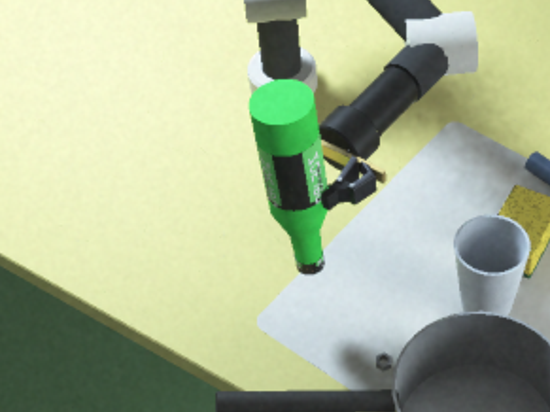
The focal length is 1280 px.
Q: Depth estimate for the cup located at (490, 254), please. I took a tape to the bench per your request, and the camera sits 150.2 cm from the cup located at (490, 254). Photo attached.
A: 150.2 cm
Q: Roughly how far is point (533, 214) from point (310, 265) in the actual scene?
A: 29.9 cm
